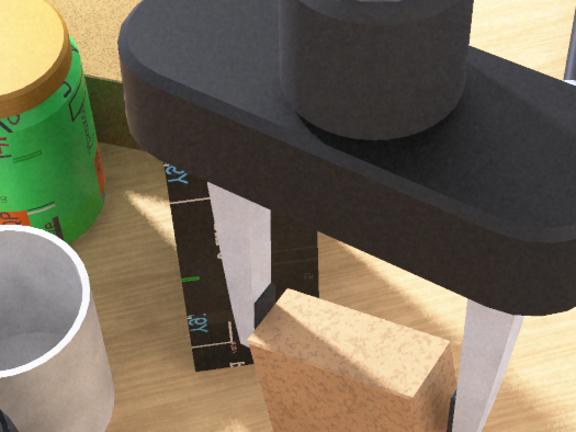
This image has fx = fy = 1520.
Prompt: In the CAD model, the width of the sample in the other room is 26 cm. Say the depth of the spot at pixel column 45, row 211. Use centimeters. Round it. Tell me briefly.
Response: Maybe 73 cm.

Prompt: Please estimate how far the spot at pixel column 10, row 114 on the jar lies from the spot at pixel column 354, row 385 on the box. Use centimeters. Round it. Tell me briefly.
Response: Around 25 cm, point to point.

